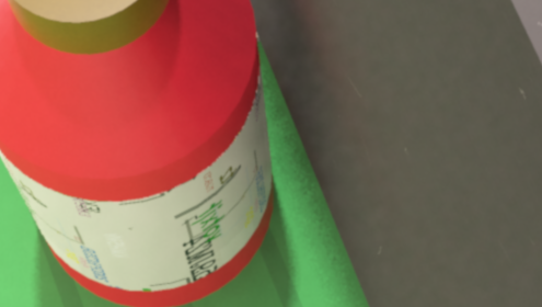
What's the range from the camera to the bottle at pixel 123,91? Depth: 298 millimetres.
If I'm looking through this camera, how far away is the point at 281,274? Its depth is about 394 millimetres.
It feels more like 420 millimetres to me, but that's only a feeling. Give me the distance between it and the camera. About 394 millimetres from the camera.
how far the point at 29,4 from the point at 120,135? Somewhere around 35 millimetres.
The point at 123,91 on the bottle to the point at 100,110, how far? Around 6 millimetres.
